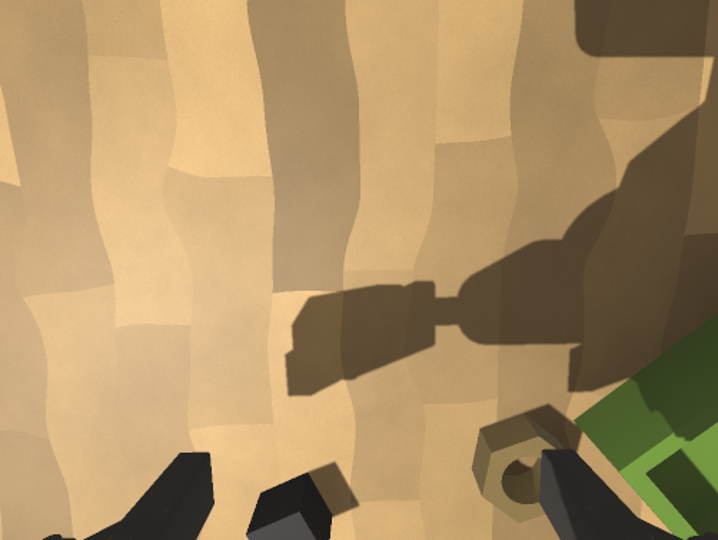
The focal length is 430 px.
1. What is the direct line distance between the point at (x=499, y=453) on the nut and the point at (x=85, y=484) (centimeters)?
17.4 cm.
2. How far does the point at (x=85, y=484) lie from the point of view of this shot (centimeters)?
18.6 cm.
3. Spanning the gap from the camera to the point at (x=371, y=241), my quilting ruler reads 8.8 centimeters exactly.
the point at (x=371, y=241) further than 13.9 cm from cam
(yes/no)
No.
